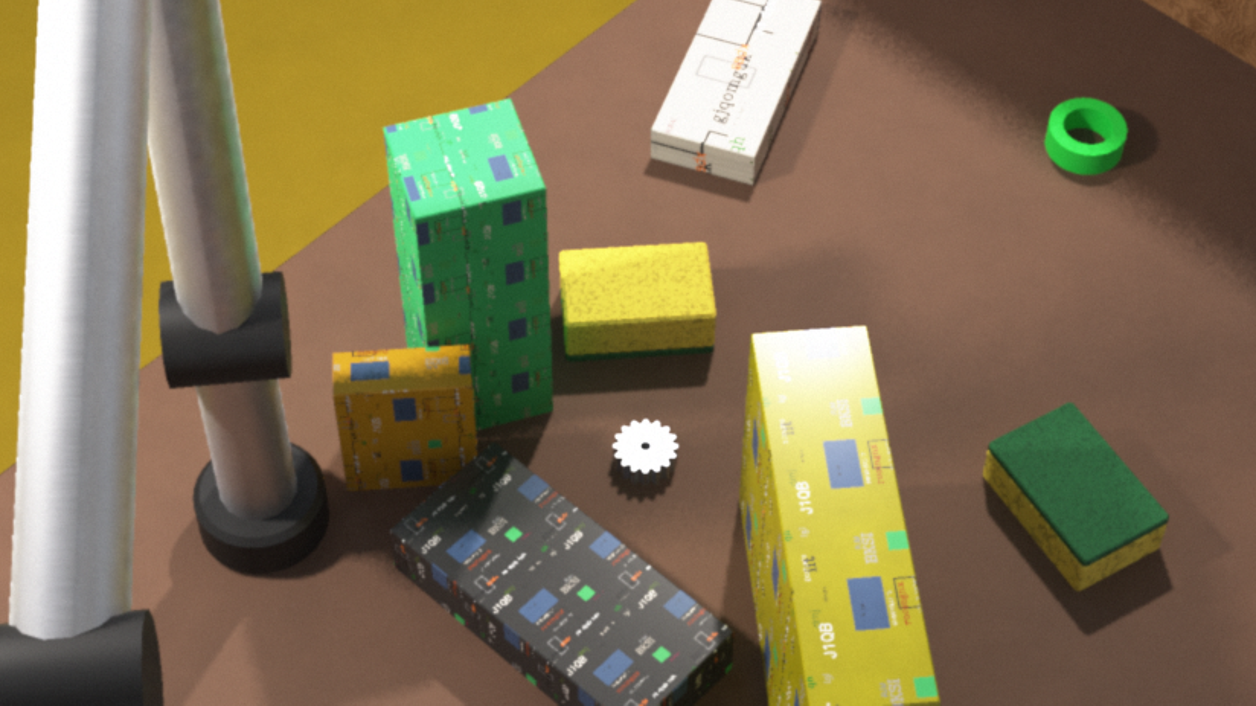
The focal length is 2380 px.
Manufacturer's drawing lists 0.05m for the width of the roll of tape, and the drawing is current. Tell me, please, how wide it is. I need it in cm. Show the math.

Real size ≈ 5.0 cm (as stated)
Answer: 5.0 cm
